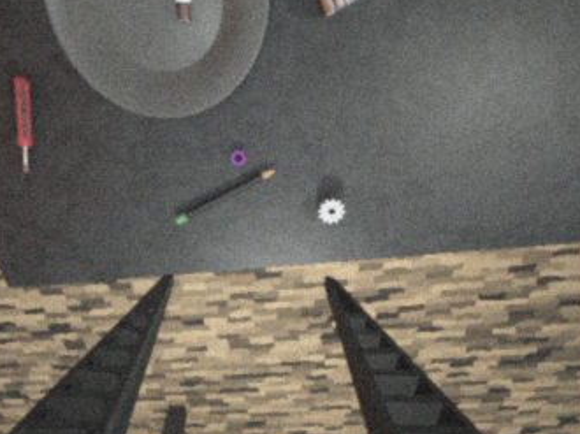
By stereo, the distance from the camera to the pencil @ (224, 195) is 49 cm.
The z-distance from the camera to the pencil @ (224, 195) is 49 cm.
